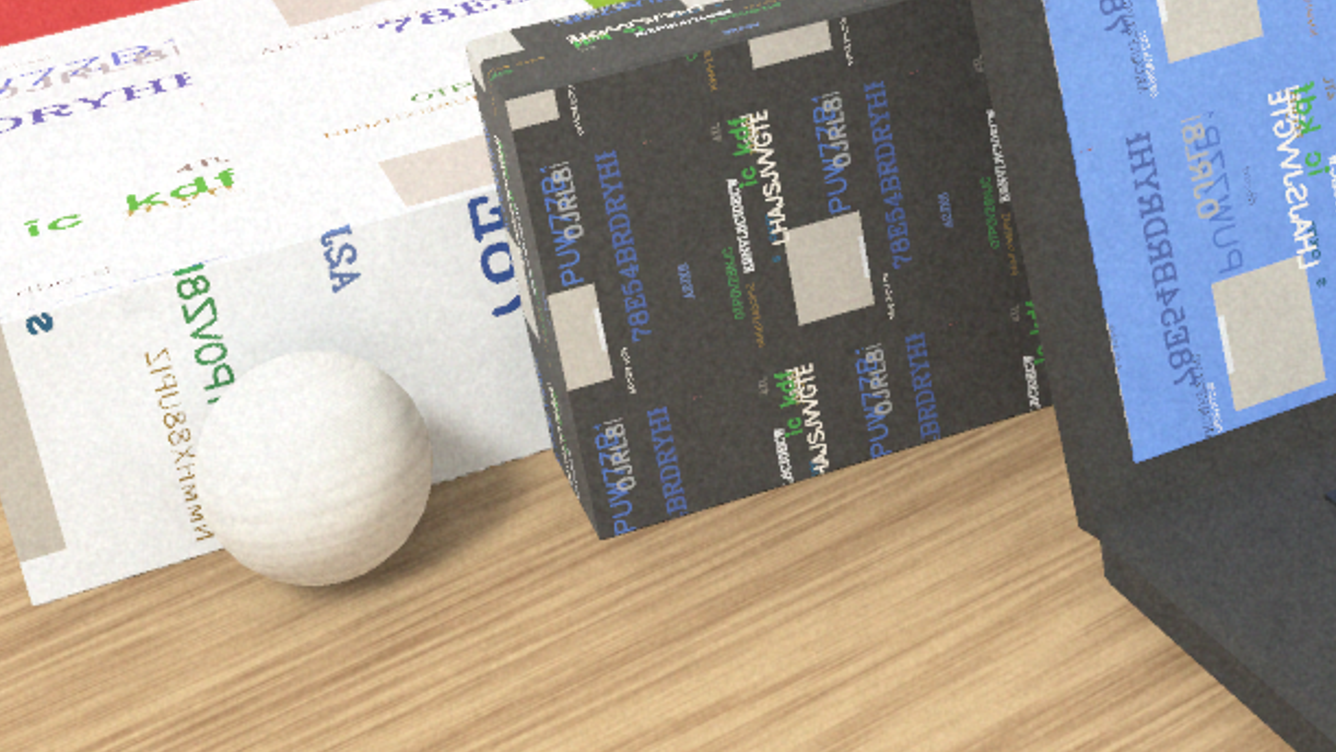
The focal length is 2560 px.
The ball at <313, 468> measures 4.1 cm across.
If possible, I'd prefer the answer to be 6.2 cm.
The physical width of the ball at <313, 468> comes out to 4.1 cm.
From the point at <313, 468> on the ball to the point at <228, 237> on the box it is 5.9 cm.
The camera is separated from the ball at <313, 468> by 45.1 cm.
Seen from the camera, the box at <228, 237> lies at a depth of 48.8 cm.
